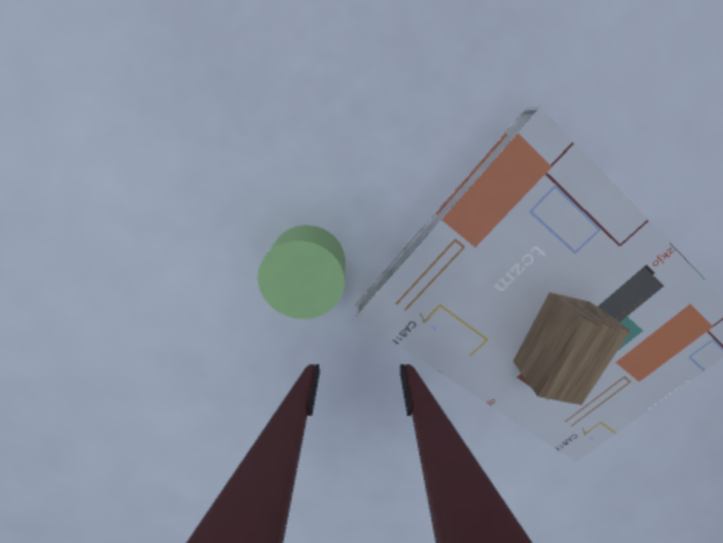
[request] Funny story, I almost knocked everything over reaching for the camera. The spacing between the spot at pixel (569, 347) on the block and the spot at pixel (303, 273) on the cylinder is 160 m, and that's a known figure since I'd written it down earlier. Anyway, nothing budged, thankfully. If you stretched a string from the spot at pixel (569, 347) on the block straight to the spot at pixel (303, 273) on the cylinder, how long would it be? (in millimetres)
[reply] 160 m can't be right. It looks like about 162 millimeters.
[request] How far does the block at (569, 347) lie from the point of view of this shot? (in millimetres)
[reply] 195 millimeters, roughly.
